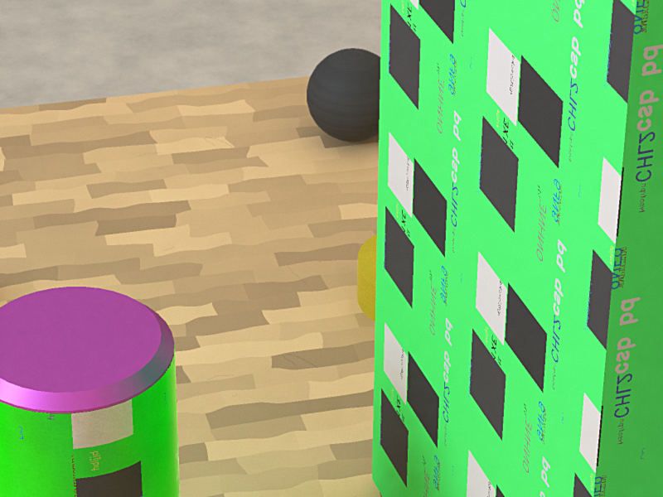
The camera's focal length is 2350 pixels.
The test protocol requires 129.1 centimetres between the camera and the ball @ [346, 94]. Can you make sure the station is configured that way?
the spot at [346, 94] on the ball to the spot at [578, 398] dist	41 centimetres
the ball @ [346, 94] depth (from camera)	105.5 centimetres
